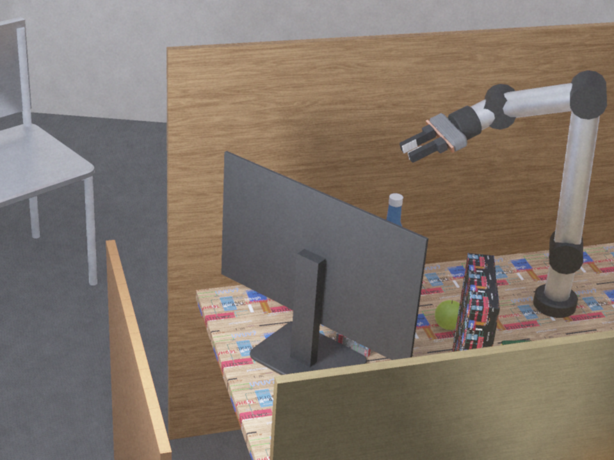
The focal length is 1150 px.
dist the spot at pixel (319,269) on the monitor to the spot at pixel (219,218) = 0.7 meters
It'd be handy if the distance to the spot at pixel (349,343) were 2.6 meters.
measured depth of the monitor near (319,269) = 2.36 meters
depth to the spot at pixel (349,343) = 2.55 meters
